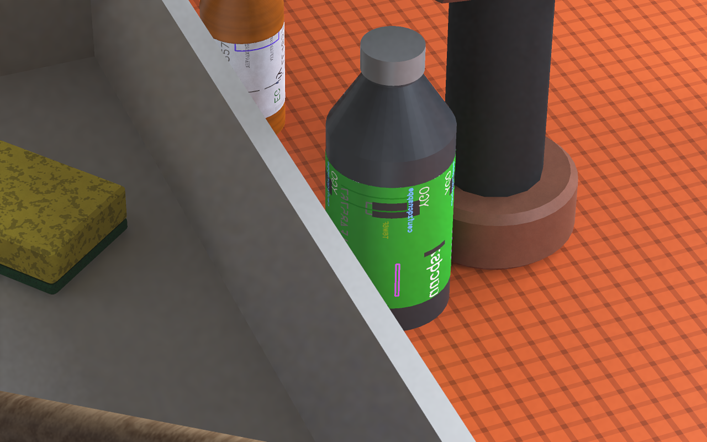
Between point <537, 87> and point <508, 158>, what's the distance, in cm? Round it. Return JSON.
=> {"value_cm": 4}
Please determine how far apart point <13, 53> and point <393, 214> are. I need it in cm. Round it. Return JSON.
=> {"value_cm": 31}
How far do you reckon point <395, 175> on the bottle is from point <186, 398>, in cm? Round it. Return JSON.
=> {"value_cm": 14}
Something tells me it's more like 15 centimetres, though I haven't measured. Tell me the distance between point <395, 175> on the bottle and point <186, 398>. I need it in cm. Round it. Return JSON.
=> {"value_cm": 14}
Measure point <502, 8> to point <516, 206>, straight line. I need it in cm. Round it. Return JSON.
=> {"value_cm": 11}
